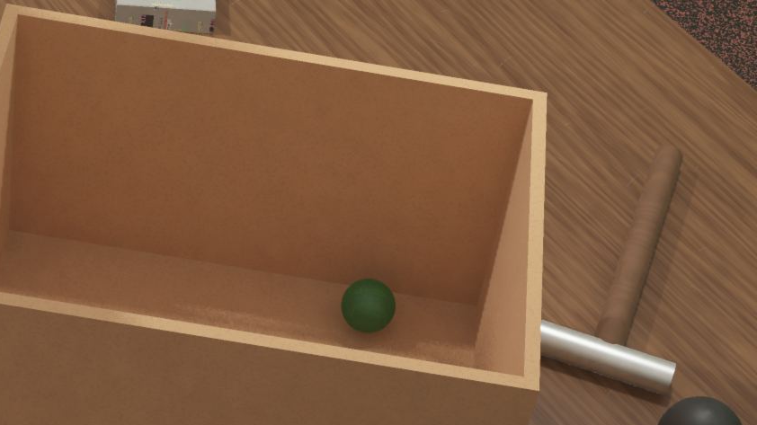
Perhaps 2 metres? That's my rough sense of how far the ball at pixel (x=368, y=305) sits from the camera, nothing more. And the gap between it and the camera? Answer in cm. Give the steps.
Real size ≈ 4.1 cm
Opposite edges: (349, 286), (387, 324)
Size in the image = √((387 - 349)² + (324 - 286)²) = 54 px
Focal length ≈ 2090 px
Depth = focal length · real size / size in the image = 2090 · 4.1 / 54 = 158.7 cm
